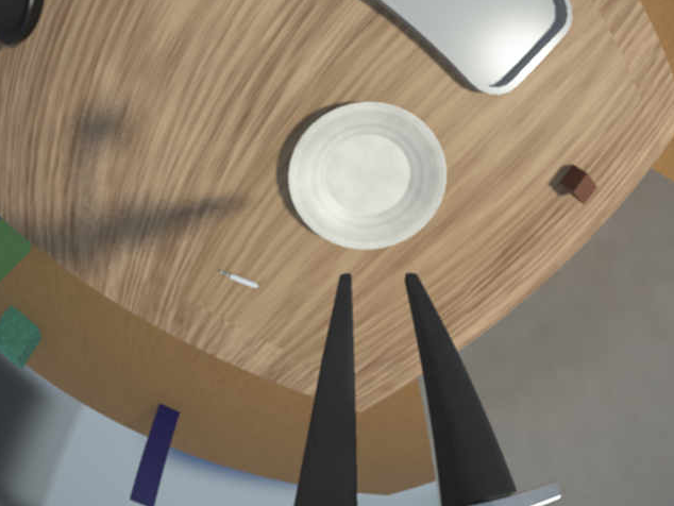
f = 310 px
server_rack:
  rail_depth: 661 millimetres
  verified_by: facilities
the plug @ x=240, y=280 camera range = 344 millimetres
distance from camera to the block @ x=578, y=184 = 249 millimetres
